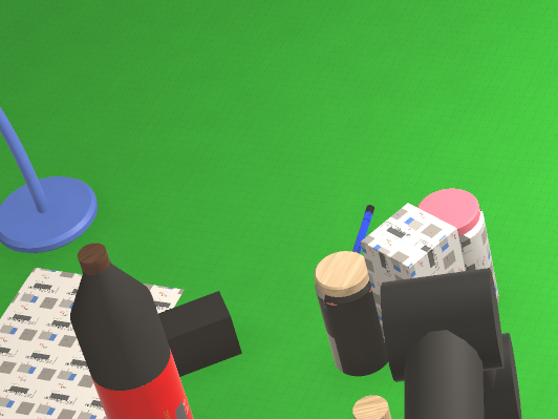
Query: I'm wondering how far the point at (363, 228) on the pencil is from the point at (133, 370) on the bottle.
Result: 0.46 m
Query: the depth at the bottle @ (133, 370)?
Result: 2.19 m
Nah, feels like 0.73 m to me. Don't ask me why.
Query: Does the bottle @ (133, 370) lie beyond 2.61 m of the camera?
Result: no
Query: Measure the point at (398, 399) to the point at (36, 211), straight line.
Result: 0.6 m
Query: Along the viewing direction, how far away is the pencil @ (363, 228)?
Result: 2.54 m
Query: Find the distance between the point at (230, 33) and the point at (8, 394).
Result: 0.69 m
